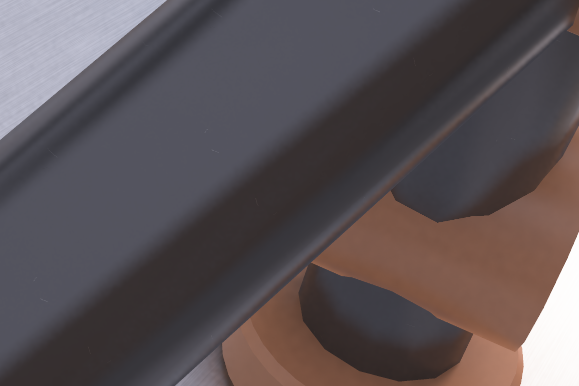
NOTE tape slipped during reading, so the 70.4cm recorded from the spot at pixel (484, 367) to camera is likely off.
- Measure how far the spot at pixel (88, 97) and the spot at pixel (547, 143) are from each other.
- 18.9cm.
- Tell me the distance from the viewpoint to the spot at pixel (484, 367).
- 56.9cm.
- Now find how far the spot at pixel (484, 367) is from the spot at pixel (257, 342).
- 10.4cm.
